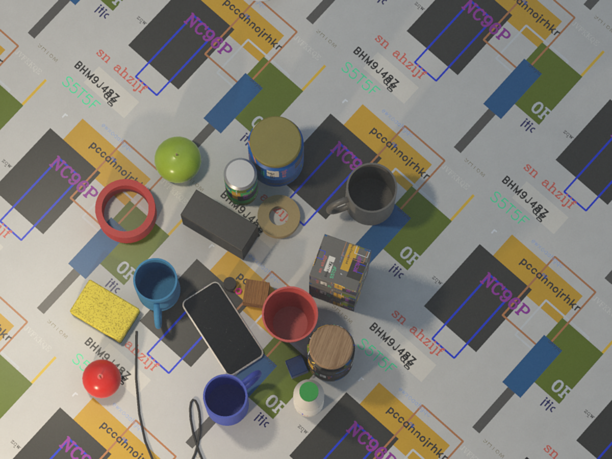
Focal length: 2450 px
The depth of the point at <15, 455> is 3.9 m.
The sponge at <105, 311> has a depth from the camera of 4 m.
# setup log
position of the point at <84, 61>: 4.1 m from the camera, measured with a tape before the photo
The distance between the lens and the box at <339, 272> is 3.8 m.
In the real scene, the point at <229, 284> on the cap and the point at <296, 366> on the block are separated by 0.2 m, point to point.
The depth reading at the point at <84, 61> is 4.1 m.
